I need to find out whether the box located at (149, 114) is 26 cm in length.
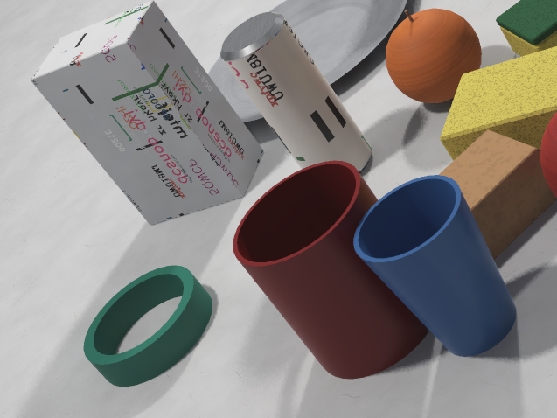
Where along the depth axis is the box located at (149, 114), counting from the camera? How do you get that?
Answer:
Real size ≈ 17.3 cm
Endpoints: (83, 28), (213, 205)
Size in pixels = √((213 - 83)² + (205 - 28)²) = 220 px
Focal length ≈ 1270 px
Distance from the camera = focal length × real size / size in pixels = 1270 × 17.3 / 220 = 99.9 cm
